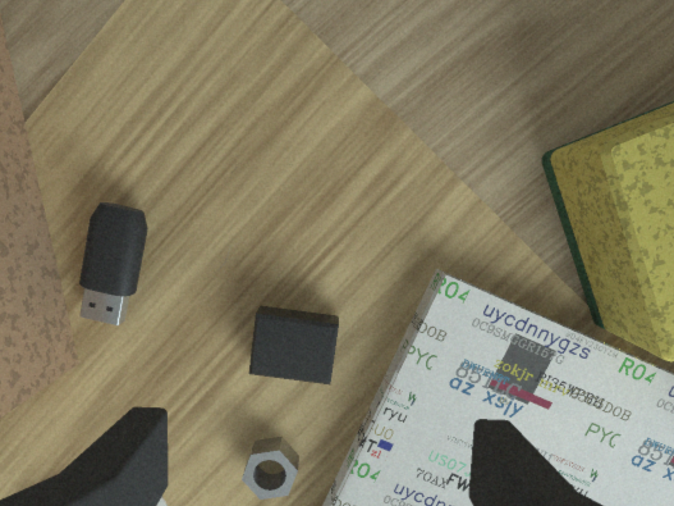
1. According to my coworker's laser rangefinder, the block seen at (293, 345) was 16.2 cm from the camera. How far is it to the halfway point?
8.1 cm.
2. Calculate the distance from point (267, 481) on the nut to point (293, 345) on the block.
Approx. 6.1 cm.
